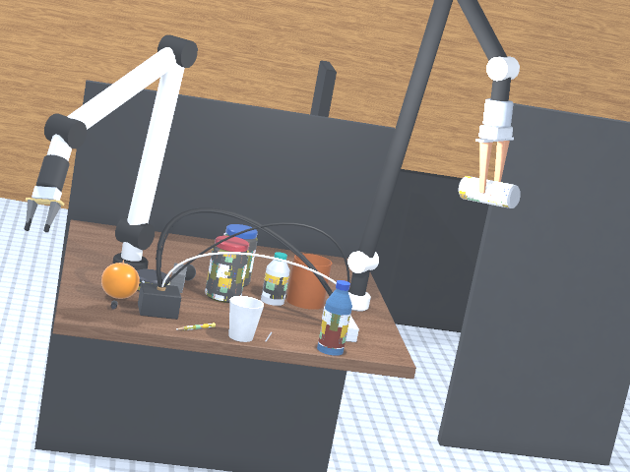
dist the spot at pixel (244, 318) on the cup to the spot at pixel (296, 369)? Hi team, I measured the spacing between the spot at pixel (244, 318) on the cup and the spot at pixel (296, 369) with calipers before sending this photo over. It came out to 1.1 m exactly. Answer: 1.1 m
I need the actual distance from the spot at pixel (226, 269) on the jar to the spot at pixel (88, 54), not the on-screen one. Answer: ~3.6 m
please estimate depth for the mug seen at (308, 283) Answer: ~4.2 m
